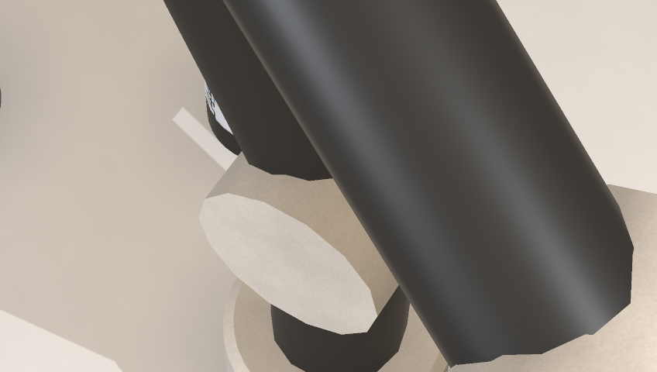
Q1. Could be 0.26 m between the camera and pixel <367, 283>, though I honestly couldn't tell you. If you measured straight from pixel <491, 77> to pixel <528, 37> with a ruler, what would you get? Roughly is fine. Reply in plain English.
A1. Somewhere around 0.39 m.

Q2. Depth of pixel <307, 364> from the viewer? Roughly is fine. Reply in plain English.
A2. It's 0.6 m away.

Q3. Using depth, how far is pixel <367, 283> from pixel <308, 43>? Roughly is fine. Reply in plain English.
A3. The distance is about 0.17 m.

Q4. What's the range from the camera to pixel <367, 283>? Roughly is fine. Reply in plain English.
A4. I'd say 0.5 m.

